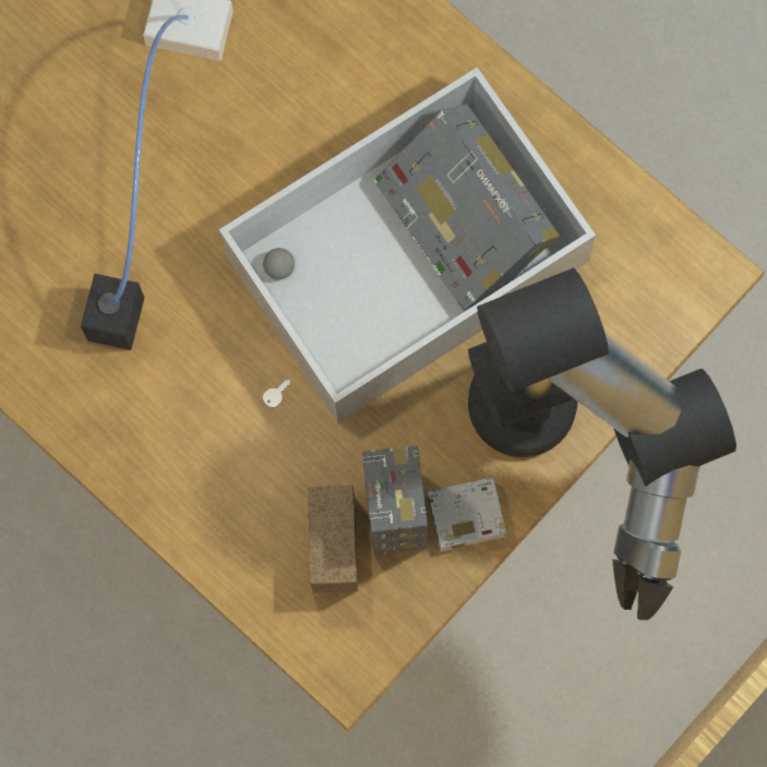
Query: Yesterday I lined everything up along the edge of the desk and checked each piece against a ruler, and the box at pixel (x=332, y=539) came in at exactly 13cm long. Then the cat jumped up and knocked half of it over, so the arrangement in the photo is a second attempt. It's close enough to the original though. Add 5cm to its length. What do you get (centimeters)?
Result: 18cm
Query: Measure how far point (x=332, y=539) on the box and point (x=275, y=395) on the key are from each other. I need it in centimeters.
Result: roughly 22cm
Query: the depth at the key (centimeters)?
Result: roughly 337cm
